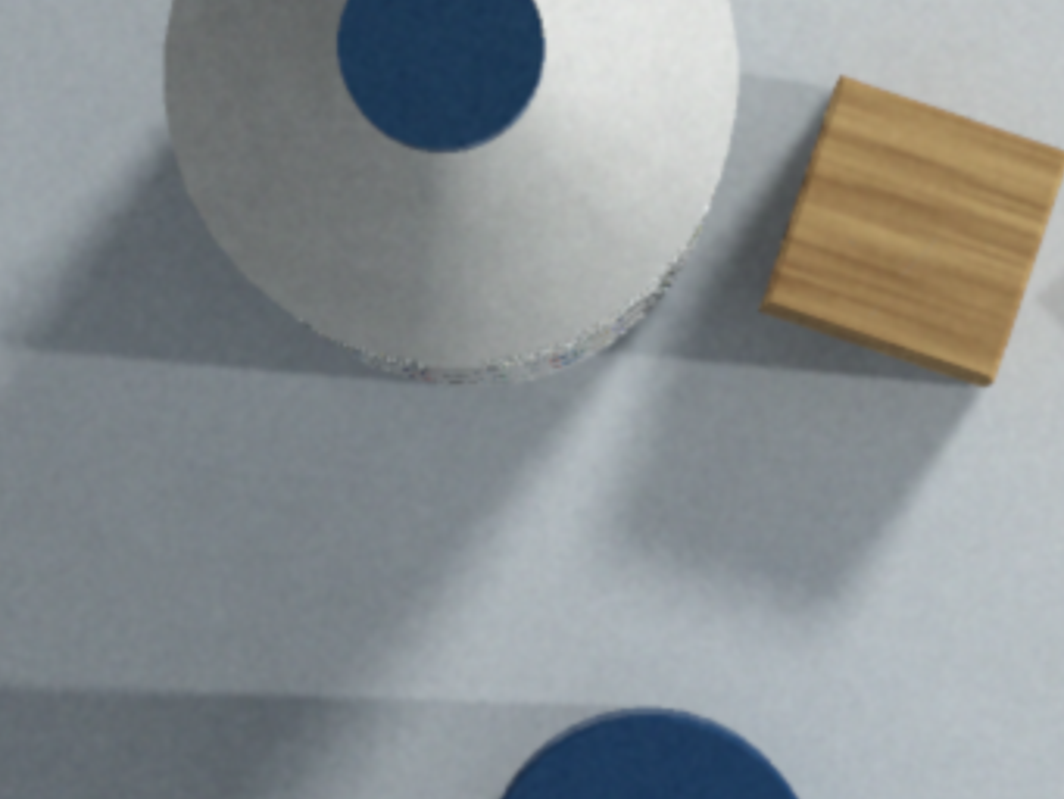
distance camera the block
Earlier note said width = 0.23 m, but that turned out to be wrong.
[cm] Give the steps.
Physical size ~ 4.3 cm
Opposite edges: (800, 194), (1031, 271)
Apparent size = sqrt((1031 - 800)**2 + (271 - 194)**2) = 243 px
Focal length ~ 8620 px
Distance = focal length * physical size / apparent size = 8620 * 4.3 / 243 = 152.5 cm
